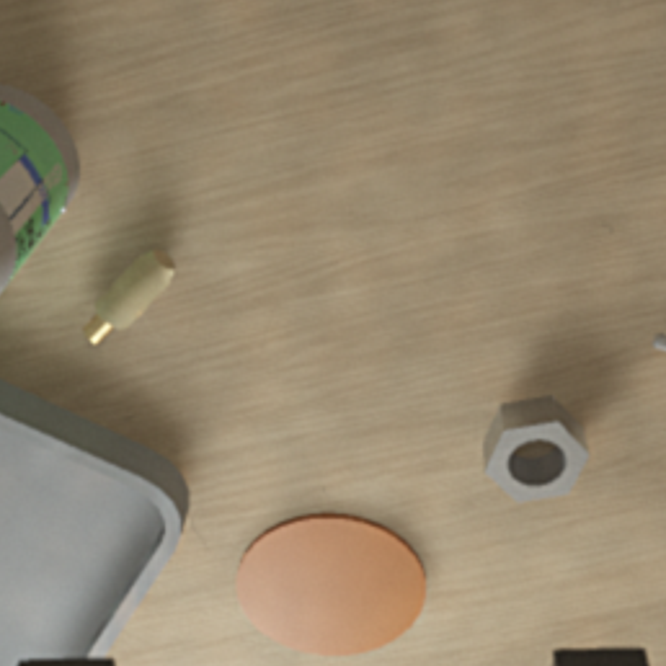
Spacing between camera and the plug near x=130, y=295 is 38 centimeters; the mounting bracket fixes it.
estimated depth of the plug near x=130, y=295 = 38 centimeters
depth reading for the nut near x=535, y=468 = 42 centimeters
